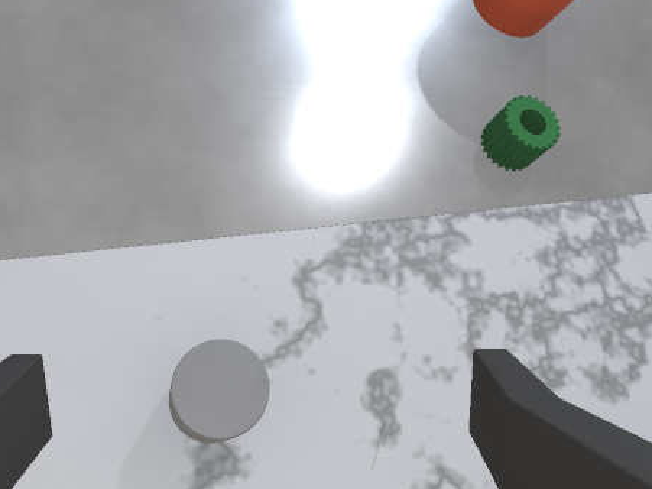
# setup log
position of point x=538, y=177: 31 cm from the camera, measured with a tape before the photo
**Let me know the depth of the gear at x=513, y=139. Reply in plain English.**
Depth: 28.8 cm.

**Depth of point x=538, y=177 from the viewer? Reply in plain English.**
31 cm from the camera.

